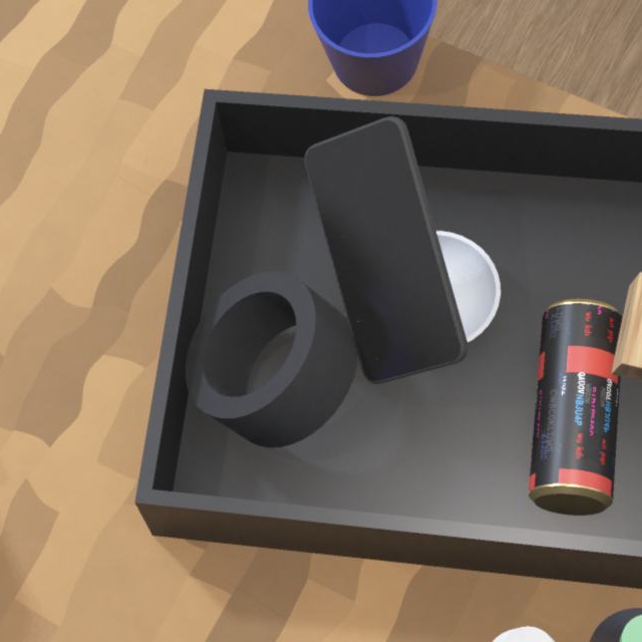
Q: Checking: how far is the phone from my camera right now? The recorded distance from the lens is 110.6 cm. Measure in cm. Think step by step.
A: Depth = 110.6 cm, as given
Answer: 110.6 cm
